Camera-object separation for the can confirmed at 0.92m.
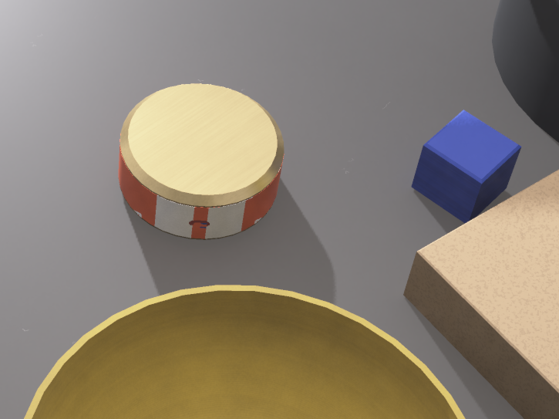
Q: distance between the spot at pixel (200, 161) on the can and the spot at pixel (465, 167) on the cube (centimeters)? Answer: 17.4 cm
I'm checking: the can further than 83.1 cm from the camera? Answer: yes
